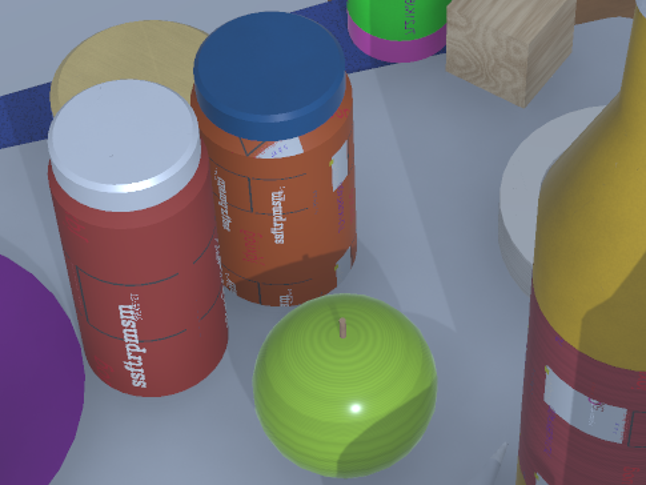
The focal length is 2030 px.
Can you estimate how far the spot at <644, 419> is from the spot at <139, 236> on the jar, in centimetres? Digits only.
19.9
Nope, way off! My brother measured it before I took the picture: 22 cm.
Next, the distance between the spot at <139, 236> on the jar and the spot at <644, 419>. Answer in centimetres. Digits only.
22
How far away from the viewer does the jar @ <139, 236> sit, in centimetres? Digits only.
83.1
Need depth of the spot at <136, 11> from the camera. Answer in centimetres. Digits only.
149.3
